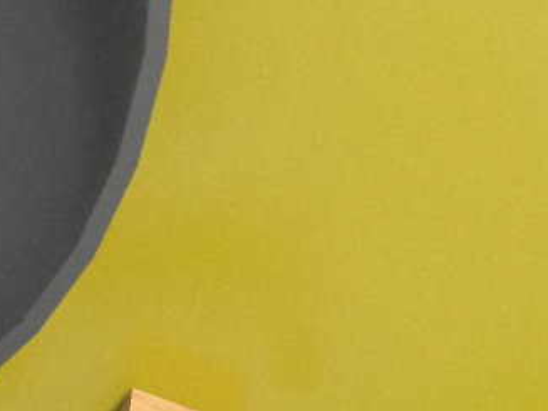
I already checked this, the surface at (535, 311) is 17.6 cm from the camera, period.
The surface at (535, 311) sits 17.6 cm from the camera.
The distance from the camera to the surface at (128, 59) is 11.1 cm.
